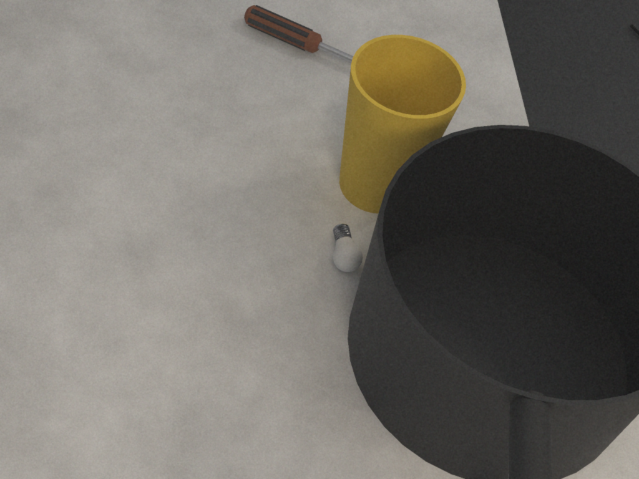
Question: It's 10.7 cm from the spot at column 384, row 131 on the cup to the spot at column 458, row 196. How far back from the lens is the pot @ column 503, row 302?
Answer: 99.4 cm.

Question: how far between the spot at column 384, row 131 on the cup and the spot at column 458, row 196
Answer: It comes to 10.7 cm.

